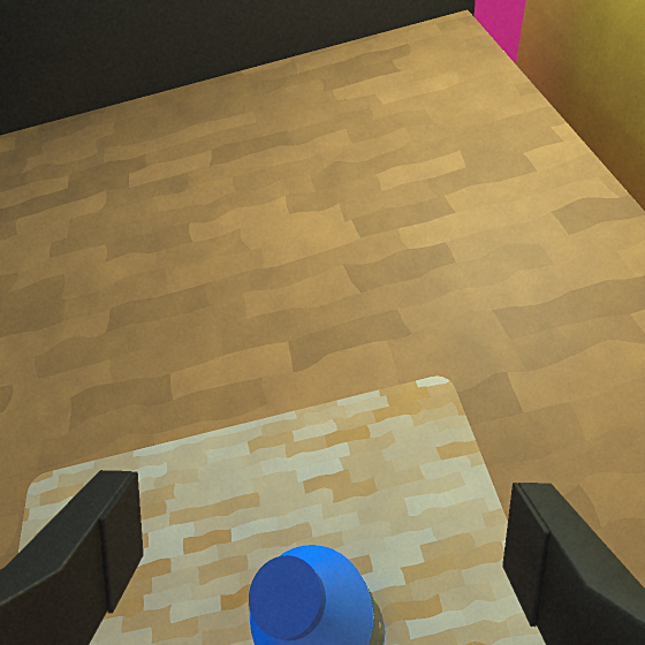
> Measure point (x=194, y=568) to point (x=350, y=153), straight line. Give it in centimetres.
~51 centimetres
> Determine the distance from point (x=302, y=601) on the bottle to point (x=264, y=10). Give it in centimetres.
~81 centimetres
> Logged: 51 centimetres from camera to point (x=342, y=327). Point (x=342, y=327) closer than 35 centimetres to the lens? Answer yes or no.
no
